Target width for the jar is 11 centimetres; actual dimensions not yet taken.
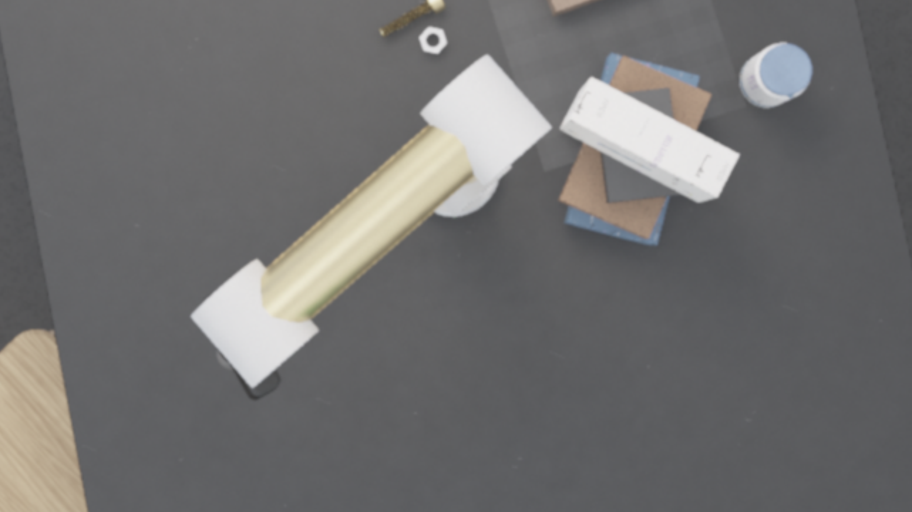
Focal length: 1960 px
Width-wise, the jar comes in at 7 centimetres.
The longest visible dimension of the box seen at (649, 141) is 21 centimetres.
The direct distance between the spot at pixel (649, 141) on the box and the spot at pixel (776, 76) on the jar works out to 25 centimetres.
